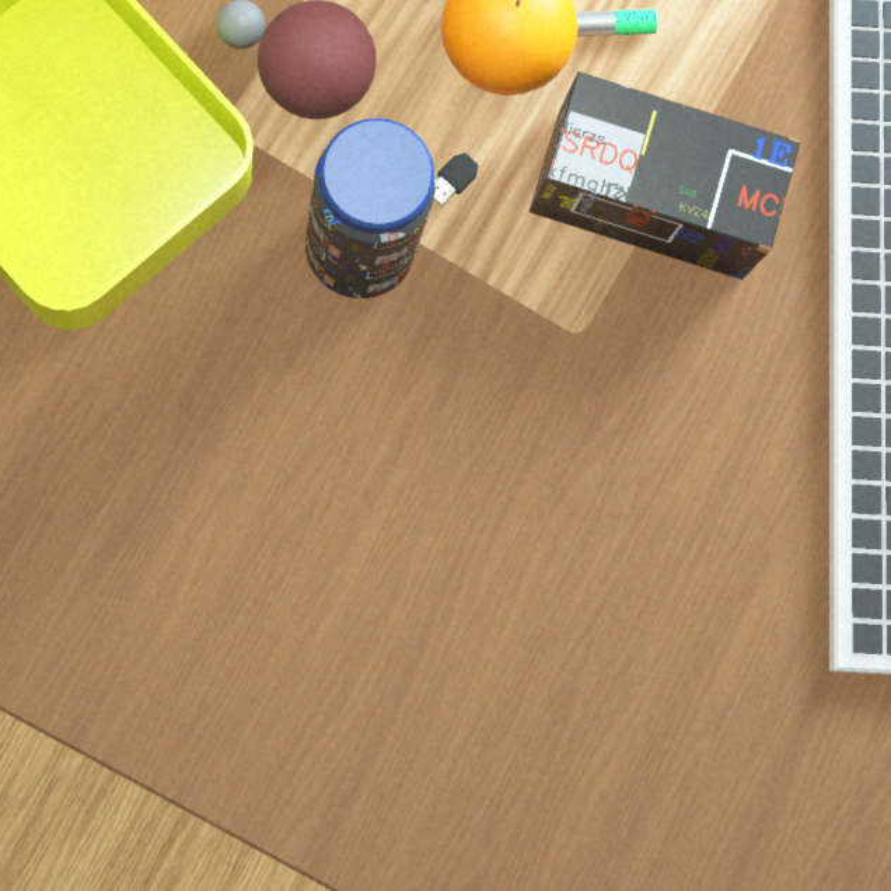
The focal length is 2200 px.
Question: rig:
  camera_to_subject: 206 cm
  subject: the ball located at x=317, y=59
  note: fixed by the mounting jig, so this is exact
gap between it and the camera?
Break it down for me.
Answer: Distance from the camera = 206.0 cm (from the question)
So the depth is 206.0 cm.
